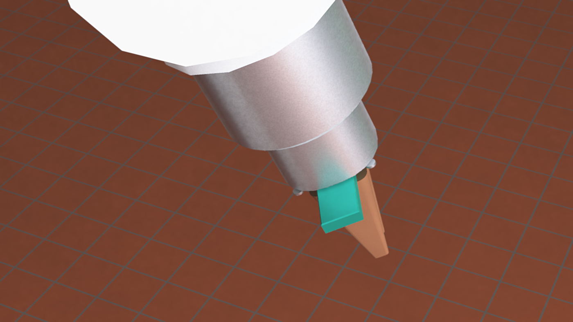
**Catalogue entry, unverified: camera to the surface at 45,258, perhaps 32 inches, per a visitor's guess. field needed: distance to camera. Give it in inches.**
Roughly 41.8 inches from the viewpoint.

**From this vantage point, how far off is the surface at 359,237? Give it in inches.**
It's 19.9 inches away.

